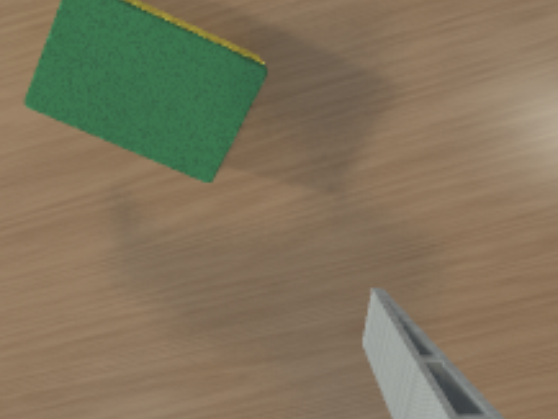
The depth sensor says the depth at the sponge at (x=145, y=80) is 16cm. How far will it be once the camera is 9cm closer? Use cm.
7
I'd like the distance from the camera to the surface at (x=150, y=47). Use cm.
15.6
